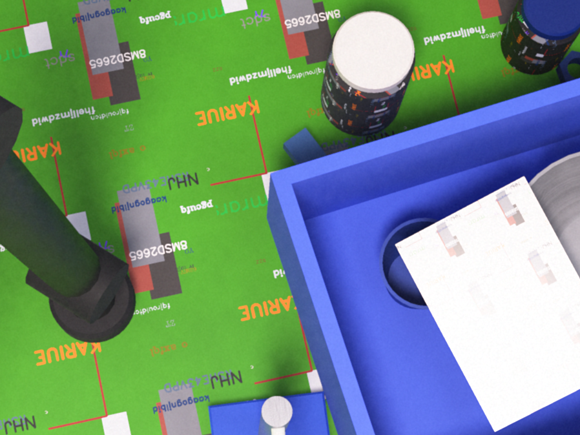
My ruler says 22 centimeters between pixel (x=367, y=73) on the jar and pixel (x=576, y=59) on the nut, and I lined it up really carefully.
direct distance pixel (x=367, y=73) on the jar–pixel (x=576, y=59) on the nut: 22 centimeters.
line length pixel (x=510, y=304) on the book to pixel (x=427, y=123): 21 centimeters.
